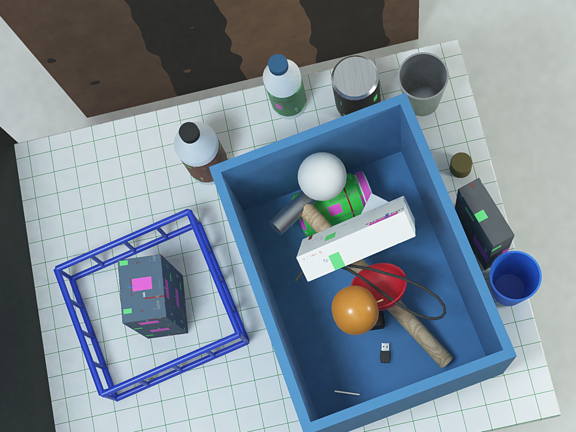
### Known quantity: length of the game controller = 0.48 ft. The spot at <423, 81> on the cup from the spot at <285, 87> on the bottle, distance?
0.8 ft

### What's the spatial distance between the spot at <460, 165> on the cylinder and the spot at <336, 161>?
0.8 ft

